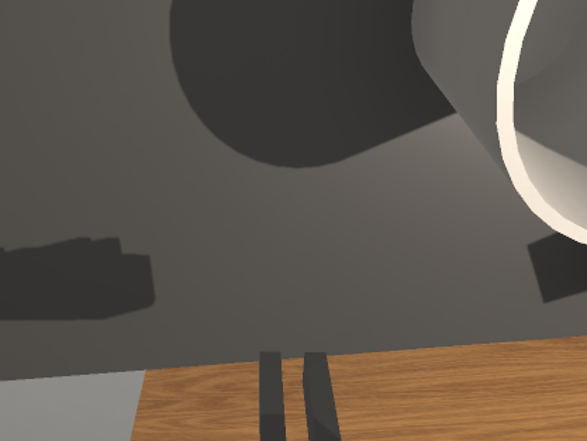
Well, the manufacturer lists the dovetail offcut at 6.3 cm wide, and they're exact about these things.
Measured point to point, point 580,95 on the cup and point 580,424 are 60.5 cm apart.
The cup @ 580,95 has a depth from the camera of 15.6 cm.
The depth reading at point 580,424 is 61.3 cm.
